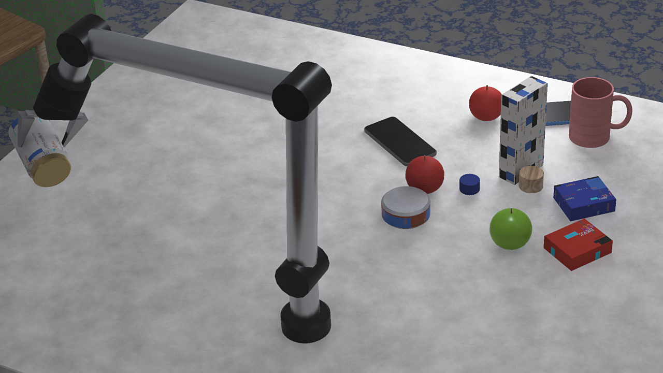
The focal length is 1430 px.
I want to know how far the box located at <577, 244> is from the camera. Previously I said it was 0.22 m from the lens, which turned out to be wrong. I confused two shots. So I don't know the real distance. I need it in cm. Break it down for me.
Physical span ≈ 9.3 cm
Opposite edges: (552, 255), (602, 233)
Apparent span = √((602 − 552)² + (255 − 233)²) = 55 px
Distance from the camera = focal length × physical span ÷ apparent span = 1430 × 9.3 ÷ 55 = 241.8 cm
